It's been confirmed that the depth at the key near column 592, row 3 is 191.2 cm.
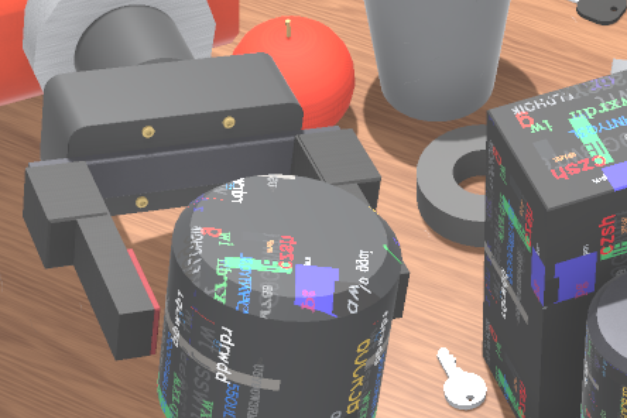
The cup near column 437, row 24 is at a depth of 174.7 cm.
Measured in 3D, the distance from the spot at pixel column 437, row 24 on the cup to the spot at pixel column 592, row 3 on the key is 21.1 cm.
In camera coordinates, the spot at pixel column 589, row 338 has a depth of 147.7 cm.
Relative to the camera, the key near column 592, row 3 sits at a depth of 191.2 cm.
